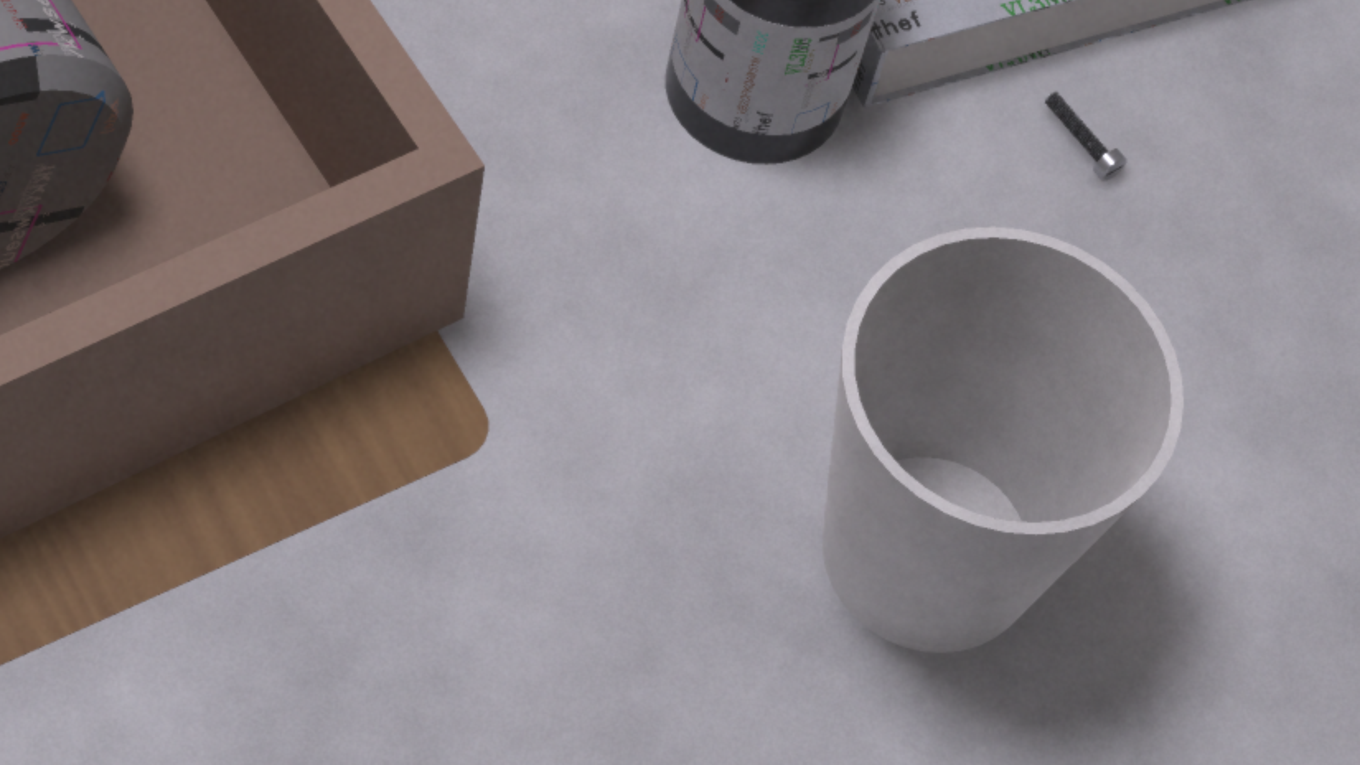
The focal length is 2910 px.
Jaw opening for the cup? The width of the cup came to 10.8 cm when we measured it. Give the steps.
Actual size ≈ 10.8 cm (given)
There's nothing to calculate: the width is 10.8 cm.
